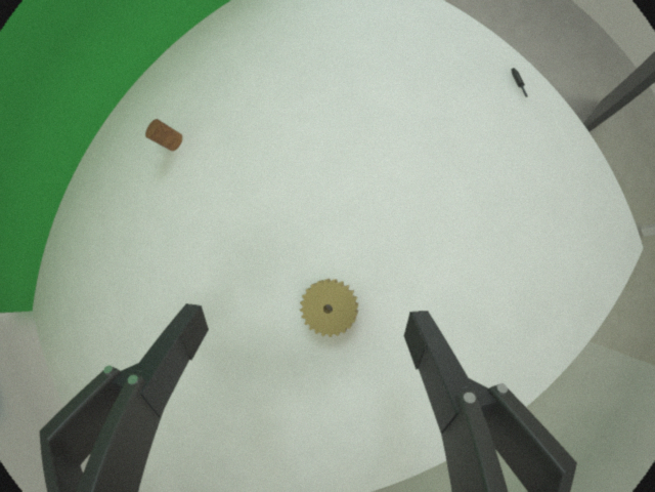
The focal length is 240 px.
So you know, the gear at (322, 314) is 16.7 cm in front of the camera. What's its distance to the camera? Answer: 16.7 cm from the camera.
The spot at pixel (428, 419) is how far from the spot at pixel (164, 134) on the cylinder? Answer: I get 36.7 cm.
